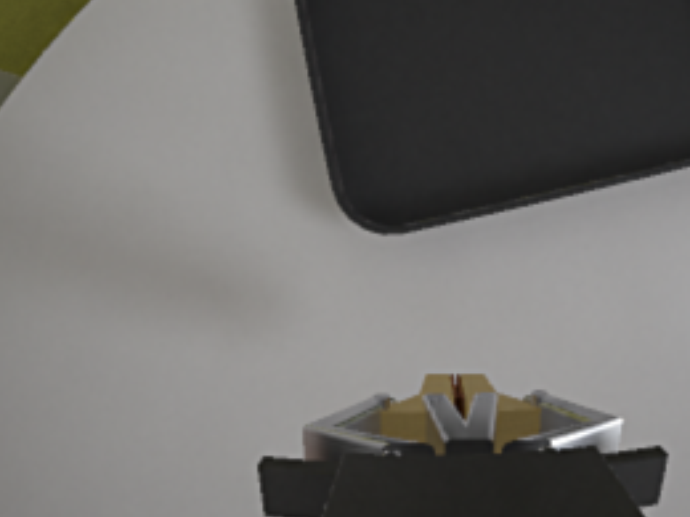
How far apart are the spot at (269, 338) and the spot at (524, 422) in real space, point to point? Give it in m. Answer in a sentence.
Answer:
In the real scene, the spot at (269, 338) and the spot at (524, 422) are separated by 0.13 m, point to point.
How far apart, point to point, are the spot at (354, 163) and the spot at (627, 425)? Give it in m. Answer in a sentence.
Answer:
In the real scene, the spot at (354, 163) and the spot at (627, 425) are separated by 0.19 m, point to point.
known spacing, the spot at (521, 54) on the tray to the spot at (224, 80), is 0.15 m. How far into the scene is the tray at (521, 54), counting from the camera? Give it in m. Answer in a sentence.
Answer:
Measured from the camera, the tray at (521, 54) is 0.21 m away.
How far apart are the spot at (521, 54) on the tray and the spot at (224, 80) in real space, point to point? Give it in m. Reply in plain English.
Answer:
Straight-line distance, the spot at (521, 54) on the tray to the spot at (224, 80): 0.15 m.
